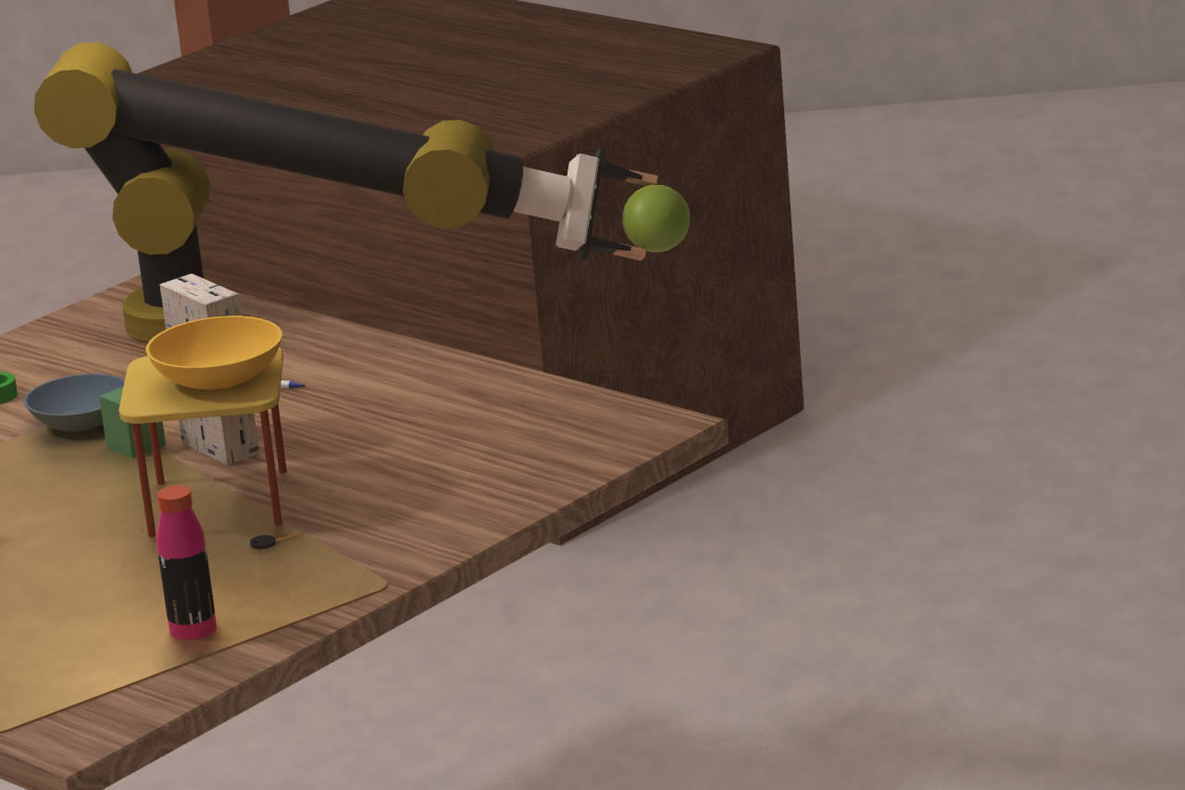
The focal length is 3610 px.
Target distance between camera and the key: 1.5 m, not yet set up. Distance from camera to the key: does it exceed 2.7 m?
yes

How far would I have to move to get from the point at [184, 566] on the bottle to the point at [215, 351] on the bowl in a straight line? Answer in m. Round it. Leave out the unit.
0.3

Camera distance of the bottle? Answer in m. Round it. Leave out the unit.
3.2

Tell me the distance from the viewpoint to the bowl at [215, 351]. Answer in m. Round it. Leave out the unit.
3.5

